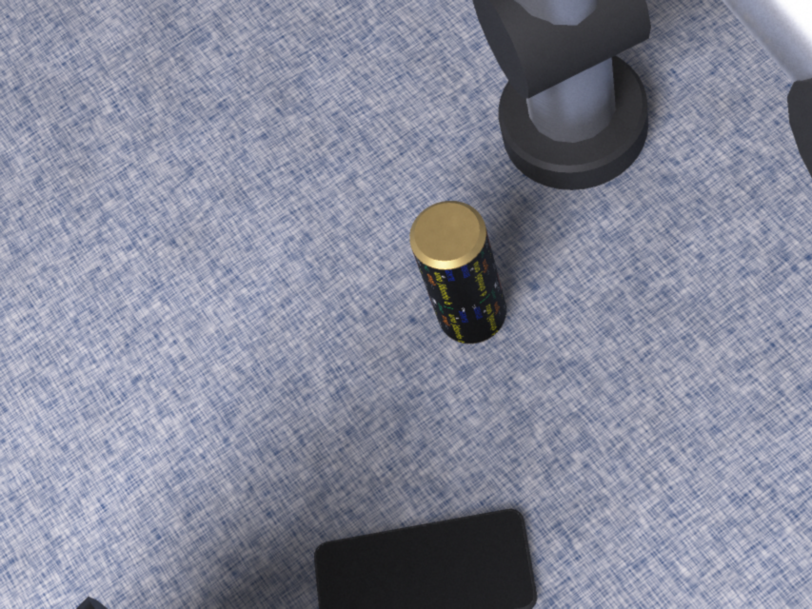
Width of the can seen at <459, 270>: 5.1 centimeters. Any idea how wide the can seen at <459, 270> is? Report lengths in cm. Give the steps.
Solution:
Physical size ~ 5.1 cm (from the question)
Answer: 5.1 cm
